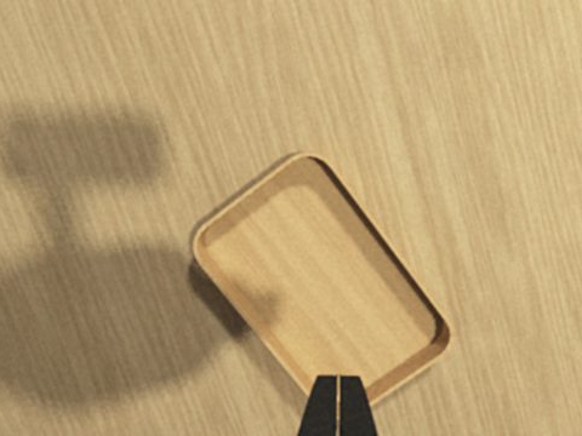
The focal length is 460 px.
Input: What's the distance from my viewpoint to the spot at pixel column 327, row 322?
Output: 11.3 in
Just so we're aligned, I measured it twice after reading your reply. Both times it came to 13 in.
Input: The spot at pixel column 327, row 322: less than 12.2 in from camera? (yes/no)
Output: no
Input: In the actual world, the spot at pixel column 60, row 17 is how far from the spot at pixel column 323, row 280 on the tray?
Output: 9.8 in
